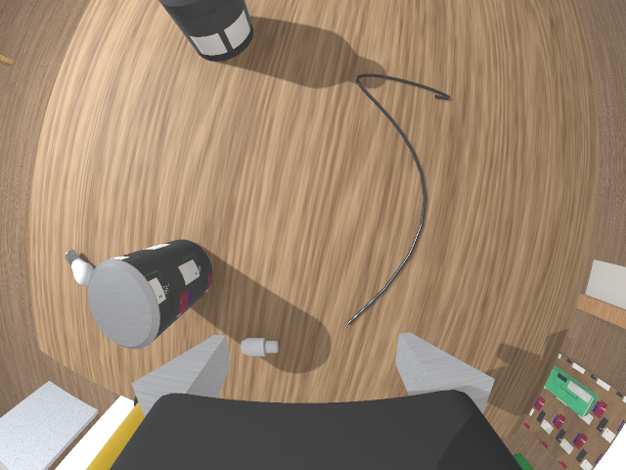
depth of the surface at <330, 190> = 26.9 cm
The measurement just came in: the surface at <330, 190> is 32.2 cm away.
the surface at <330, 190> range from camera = 32.2 cm
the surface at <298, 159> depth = 31.7 cm
